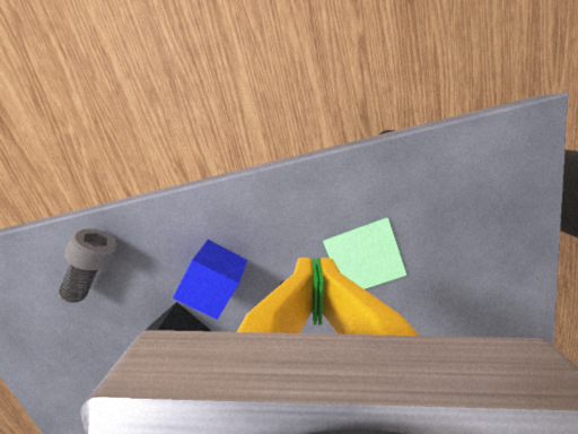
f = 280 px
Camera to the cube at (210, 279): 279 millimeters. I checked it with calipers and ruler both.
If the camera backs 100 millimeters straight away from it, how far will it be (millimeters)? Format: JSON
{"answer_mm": 379}
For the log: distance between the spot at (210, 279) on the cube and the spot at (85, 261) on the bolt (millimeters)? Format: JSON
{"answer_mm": 132}
